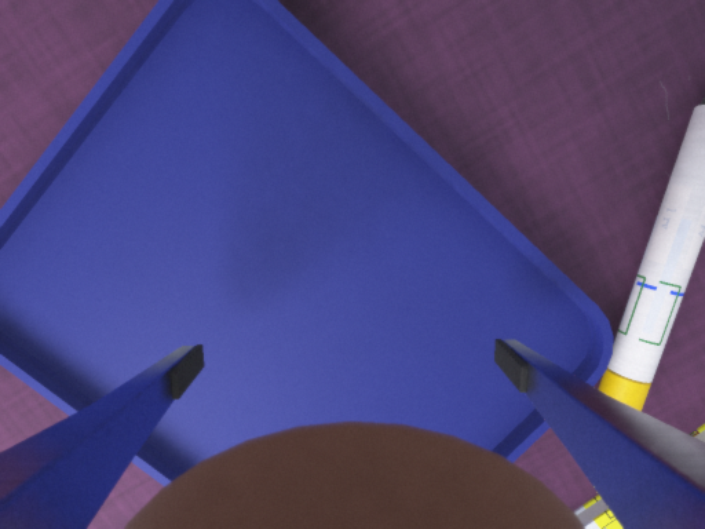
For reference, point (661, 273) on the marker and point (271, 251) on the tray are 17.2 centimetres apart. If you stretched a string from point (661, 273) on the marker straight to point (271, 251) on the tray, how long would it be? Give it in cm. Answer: 17.2 centimeters
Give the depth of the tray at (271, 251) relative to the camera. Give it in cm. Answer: 20.6 centimeters
